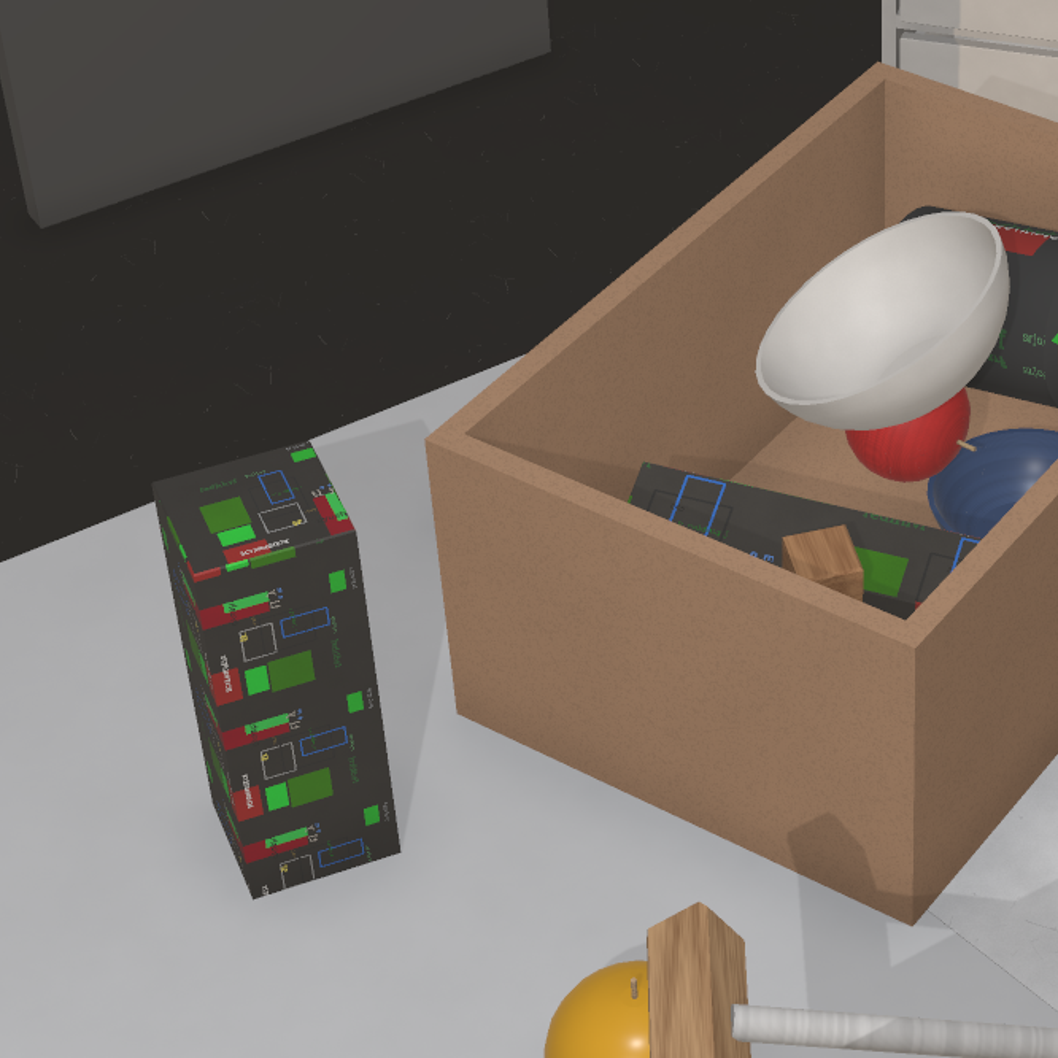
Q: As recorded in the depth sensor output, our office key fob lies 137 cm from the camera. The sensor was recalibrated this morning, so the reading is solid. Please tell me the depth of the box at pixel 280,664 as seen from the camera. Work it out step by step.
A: Physical size: about 8.1 cm
Endpoints: (191, 686), (372, 652)
Apparent size = sqrt((372 - 191)^2 + (686 - 652)^2) = 184 px
Focal length: about 3130 px
Distance from the camera = focal length * physical size / apparent size = 3130 * 8.1 / 184 = 137.8 cm
